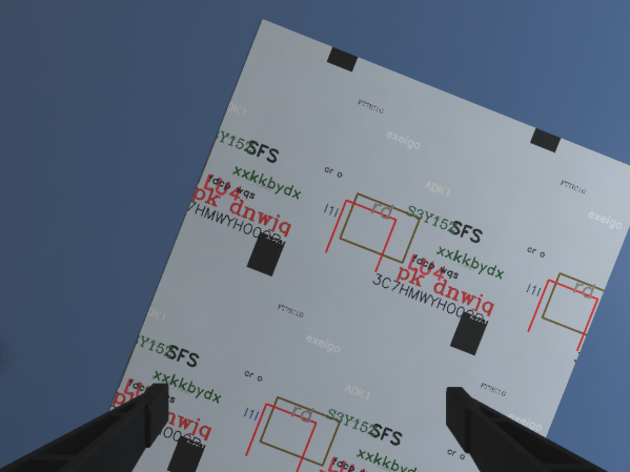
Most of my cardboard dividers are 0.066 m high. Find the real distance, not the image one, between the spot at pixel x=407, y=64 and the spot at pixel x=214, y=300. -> About 0.153 m.
